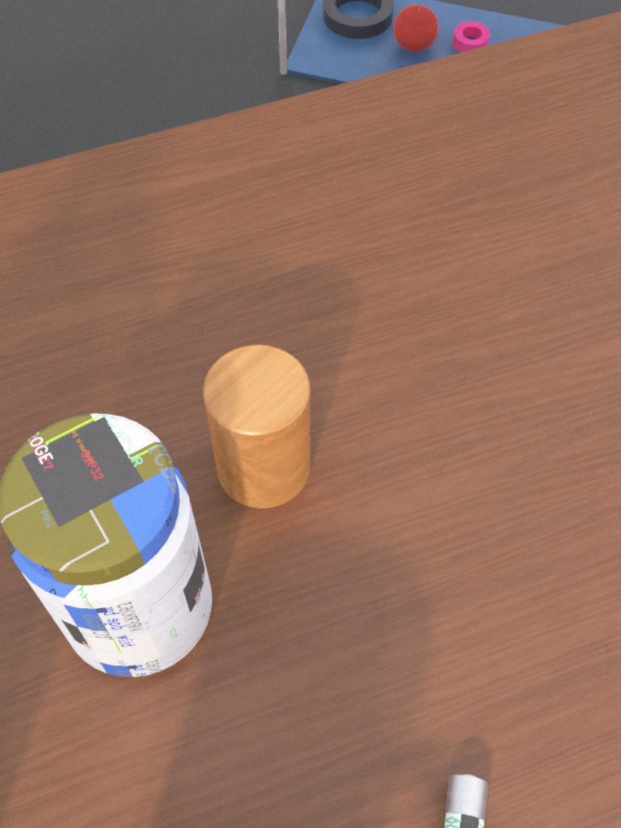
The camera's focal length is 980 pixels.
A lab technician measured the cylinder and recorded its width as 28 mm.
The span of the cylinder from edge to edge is 28 mm.
